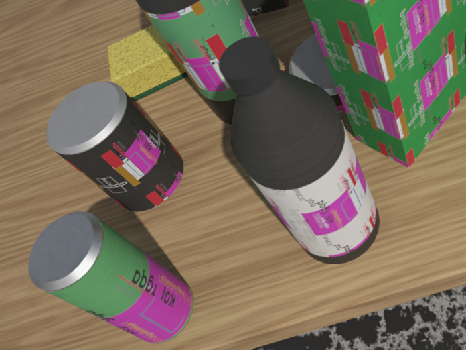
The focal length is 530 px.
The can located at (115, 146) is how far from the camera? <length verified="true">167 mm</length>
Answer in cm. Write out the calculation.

Actual span = 16.7 cm (from the question)
Edge pixels: (63, 99), (175, 190)
Apparent span = sqrt((175 - 63)^2 + (190 - 99)^2) = 144 px
Depth = focal length * actual span / apparent span = 530 * 16.7 / 144 = 61.5 cm
